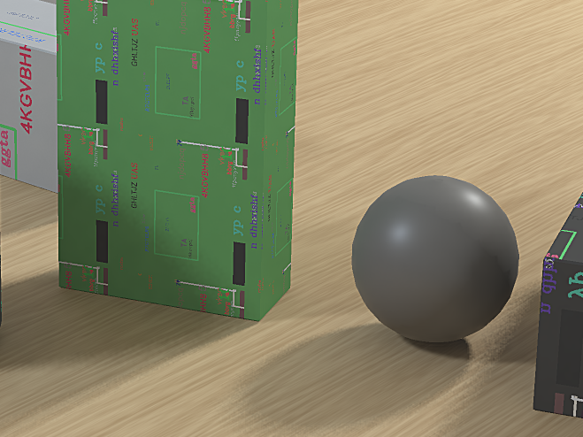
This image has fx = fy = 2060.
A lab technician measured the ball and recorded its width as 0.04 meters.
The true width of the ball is 0.04 meters.
